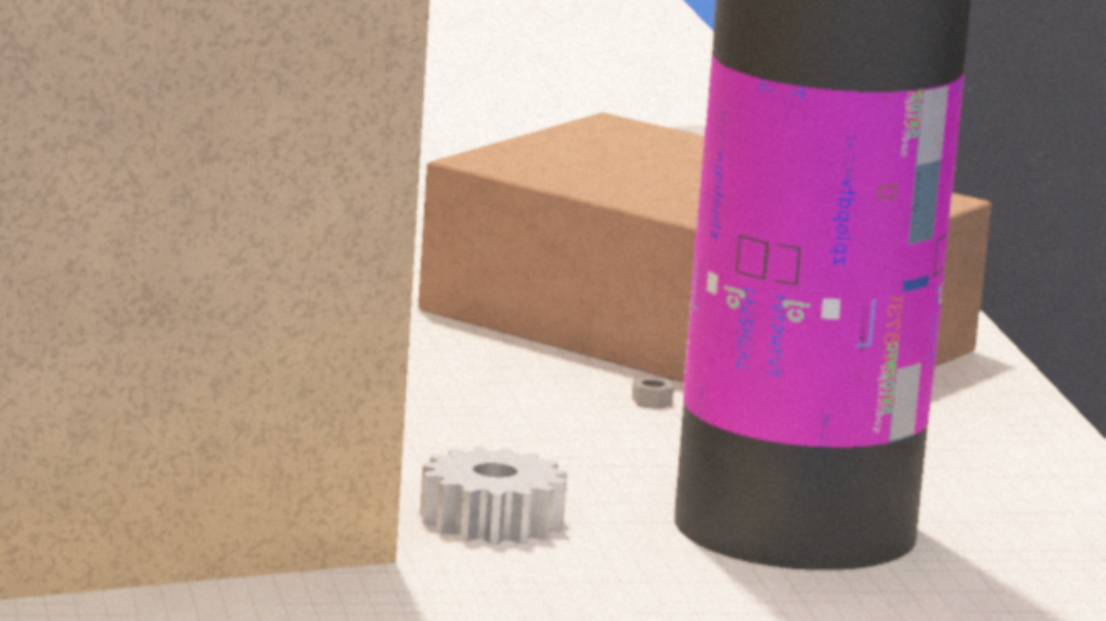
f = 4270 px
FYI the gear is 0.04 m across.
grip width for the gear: 0.04 m
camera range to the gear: 1.17 m
